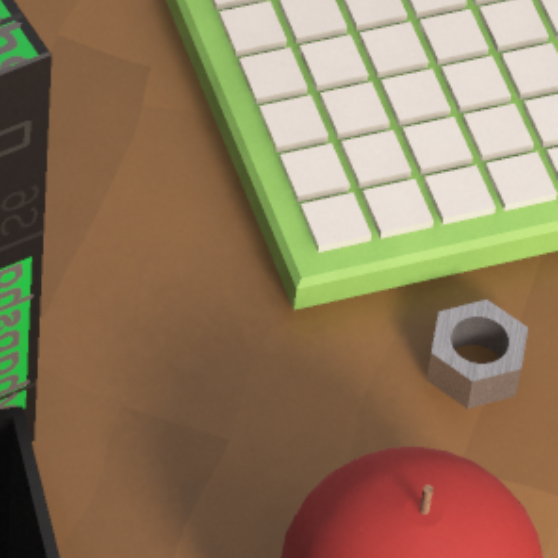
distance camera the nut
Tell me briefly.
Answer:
The nut sits about 45.7 inches away.
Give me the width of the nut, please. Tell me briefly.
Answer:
roughly 1 inch
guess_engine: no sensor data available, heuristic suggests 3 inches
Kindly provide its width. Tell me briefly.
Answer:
Maybe 1 inch.
